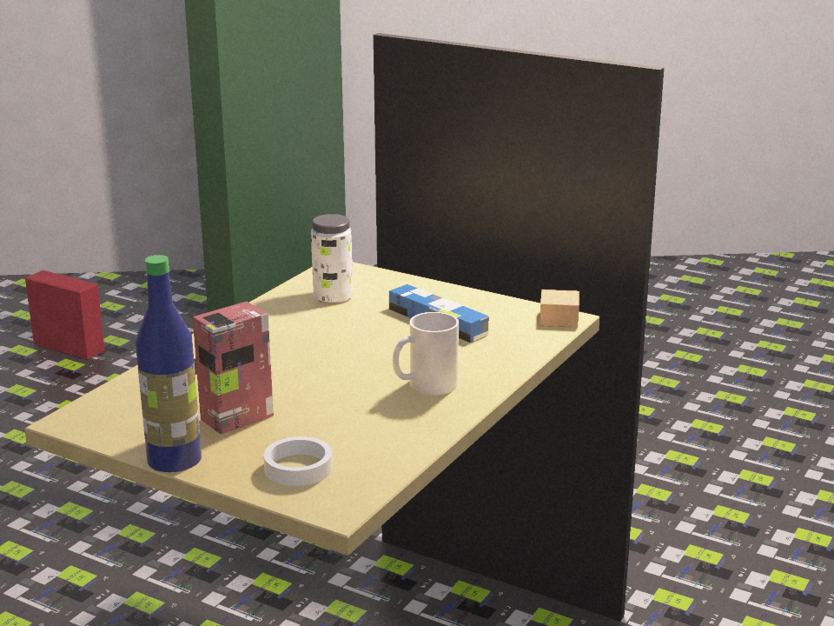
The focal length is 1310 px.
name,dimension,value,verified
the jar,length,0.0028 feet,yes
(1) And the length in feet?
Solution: About 0.5 feet, going by the photo. Is 0.0028 feet a typo?
